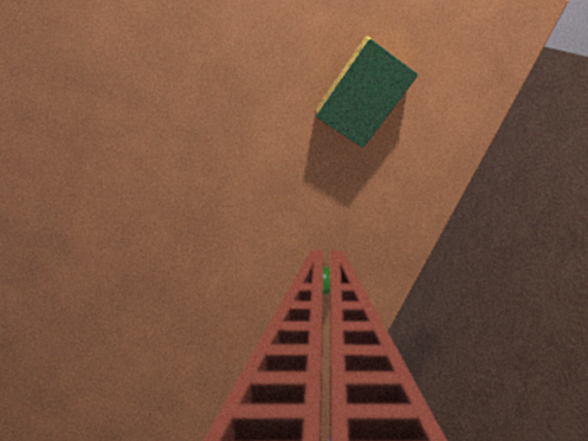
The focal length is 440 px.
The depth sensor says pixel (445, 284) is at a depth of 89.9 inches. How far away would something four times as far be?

That comes to 359.6 inches.

